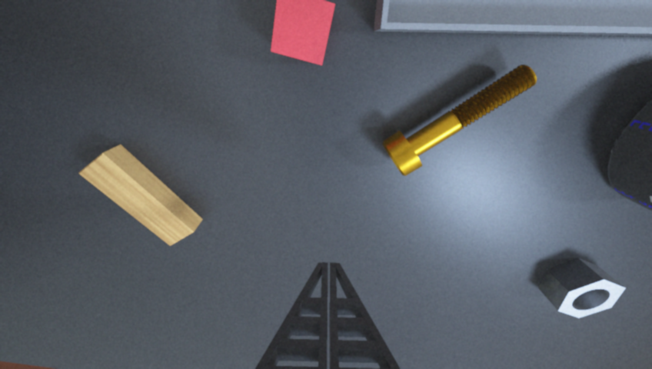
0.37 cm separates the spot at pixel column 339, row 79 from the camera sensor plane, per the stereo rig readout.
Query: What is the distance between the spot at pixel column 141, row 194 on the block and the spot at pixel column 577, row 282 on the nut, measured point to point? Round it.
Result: They're about 30 cm apart.
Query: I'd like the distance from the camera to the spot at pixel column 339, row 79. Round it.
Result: That 0.37 cm doesn't fit this picture. I'd estimate 13 cm.
